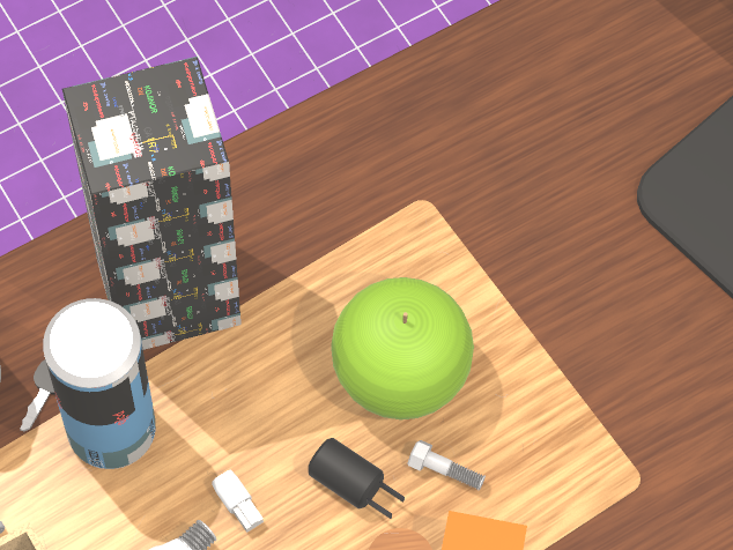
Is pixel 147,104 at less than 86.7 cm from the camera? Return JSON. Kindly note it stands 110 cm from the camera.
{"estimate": false}
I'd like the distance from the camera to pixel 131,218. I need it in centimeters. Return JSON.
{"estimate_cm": 111.2}
